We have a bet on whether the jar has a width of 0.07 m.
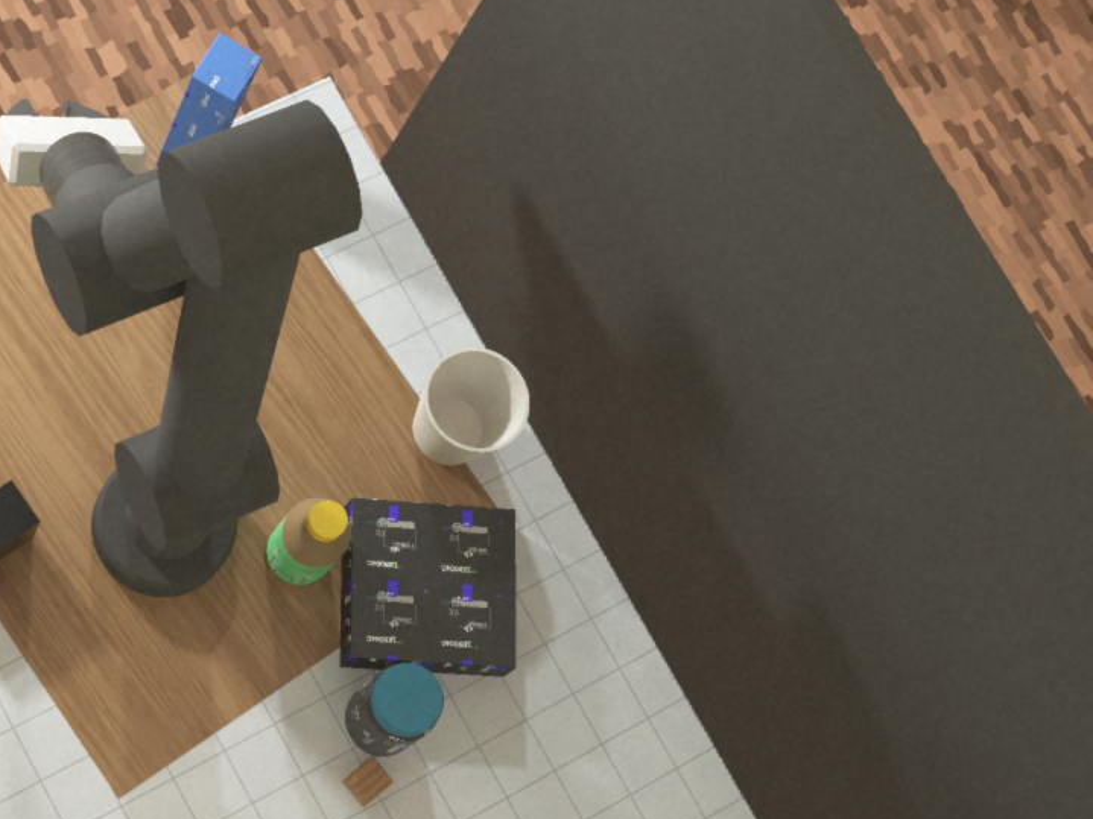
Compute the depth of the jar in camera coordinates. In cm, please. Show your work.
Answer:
Real span ≈ 5.8 cm
Endpoints: (373, 678), (415, 741)
Span in pixels = √((415 − 373)² + (741 − 678)²) = 76 px
Focal length ≈ 2670 px
Distance from the camera = focal length × real span / span in pixels = 2670 × 5.8 / 76 = 203.8 cm
